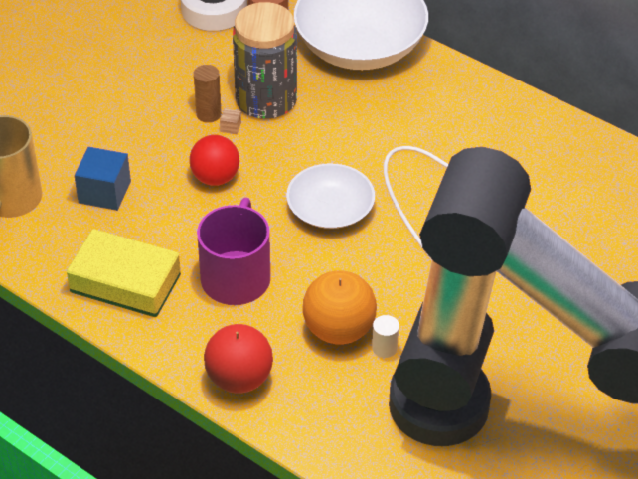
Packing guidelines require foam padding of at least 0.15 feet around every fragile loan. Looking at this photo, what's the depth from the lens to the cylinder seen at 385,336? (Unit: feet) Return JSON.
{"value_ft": 5.7}
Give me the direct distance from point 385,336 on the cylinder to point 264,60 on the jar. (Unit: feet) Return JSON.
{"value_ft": 1.3}
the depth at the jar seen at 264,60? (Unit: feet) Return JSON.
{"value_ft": 6.4}
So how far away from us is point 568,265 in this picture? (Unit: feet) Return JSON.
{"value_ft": 4.9}
